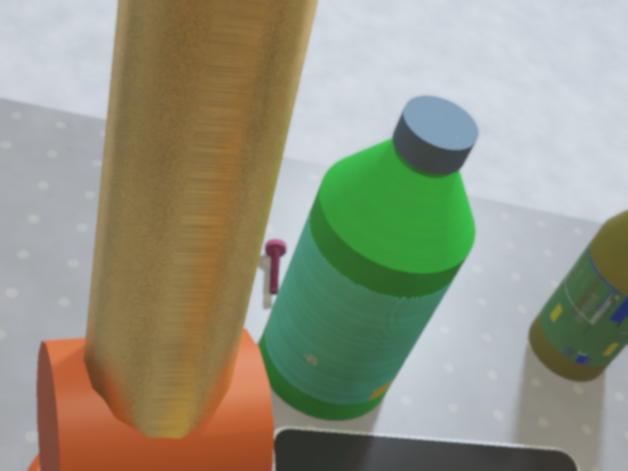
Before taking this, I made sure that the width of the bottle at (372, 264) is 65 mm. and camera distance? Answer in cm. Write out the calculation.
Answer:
True size ≈ 6.5 cm, as given
Edges: (307, 217), (444, 296)
Size in the image = sqrt((444 - 307)^2 + (296 - 217)^2) = 158 px
Focal length ≈ 940 px
Depth = focal length * true size / size in the image = 940 * 6.5 / 158 = 38.7 cm
